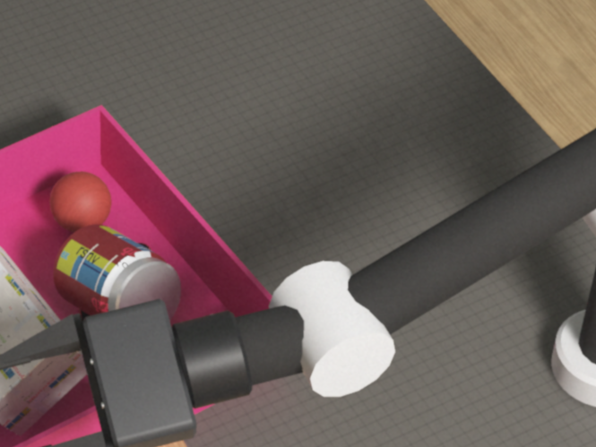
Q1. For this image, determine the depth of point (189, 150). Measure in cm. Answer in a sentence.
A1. Point (189, 150) sits about 214 centimeters away.

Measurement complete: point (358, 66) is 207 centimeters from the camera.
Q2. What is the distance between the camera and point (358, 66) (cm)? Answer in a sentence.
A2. You said it's 207 centimeters.

